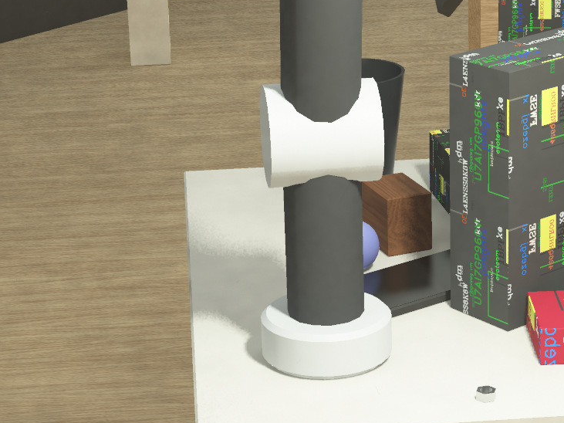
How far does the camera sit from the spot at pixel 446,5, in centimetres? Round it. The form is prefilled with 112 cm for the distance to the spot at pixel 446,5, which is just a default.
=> 100
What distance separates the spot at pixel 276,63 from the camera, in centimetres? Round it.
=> 483
